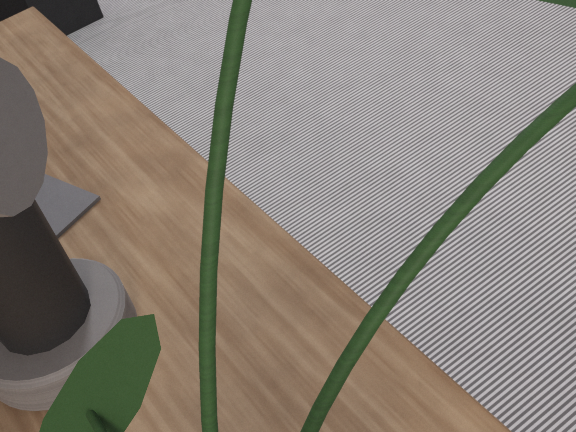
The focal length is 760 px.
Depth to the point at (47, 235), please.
48.5 cm.

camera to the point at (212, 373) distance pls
17.6 cm.

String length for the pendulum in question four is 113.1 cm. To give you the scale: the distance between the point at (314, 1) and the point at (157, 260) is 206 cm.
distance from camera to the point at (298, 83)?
219.6 cm.

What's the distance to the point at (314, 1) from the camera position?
252.1 cm.

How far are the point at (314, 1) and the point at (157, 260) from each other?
206 cm.

